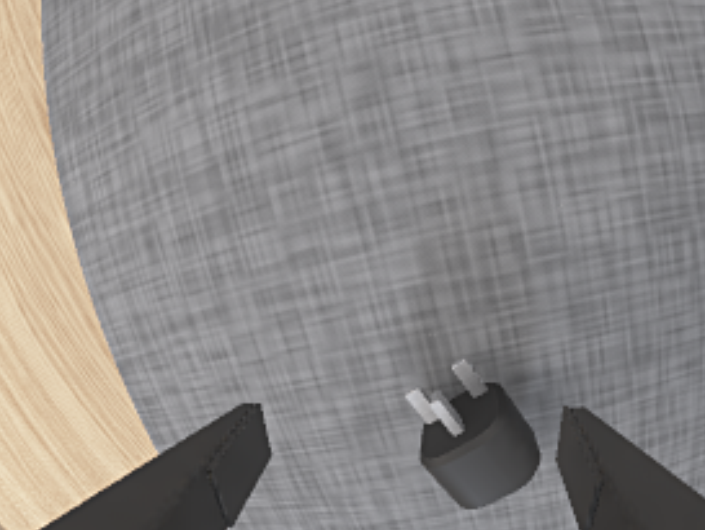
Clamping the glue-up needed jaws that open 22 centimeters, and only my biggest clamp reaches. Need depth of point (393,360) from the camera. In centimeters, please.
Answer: 18 centimeters.
